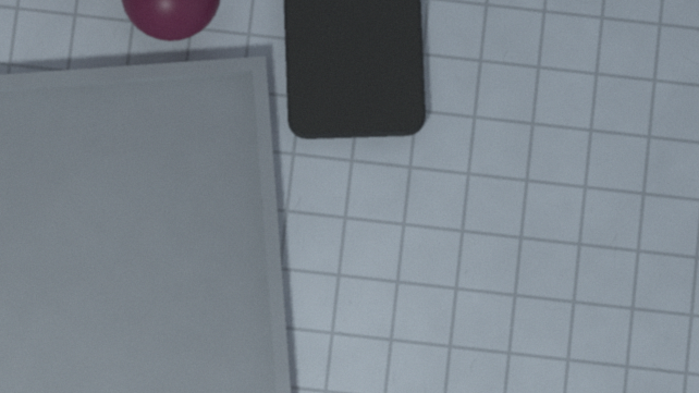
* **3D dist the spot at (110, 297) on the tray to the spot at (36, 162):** 0.09 meters
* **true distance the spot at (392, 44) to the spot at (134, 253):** 0.19 meters
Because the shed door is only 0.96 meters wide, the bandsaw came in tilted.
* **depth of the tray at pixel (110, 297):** 2.03 meters
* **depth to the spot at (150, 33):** 2.03 meters
